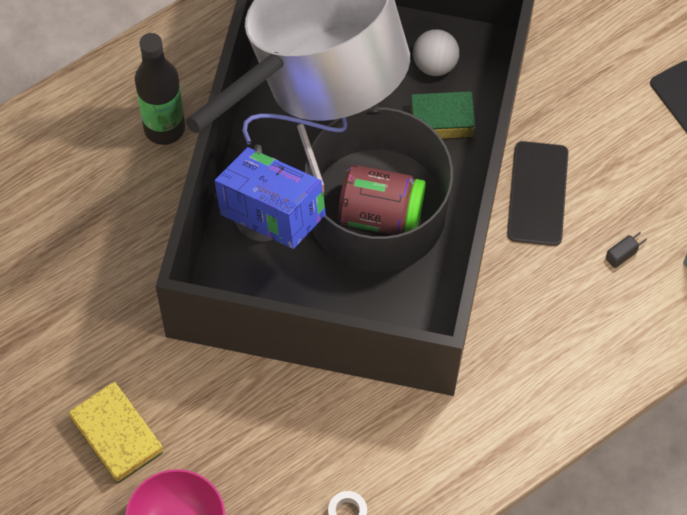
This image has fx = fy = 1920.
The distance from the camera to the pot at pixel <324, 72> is 8.1 ft.
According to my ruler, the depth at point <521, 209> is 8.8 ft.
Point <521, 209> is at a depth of 8.8 ft.
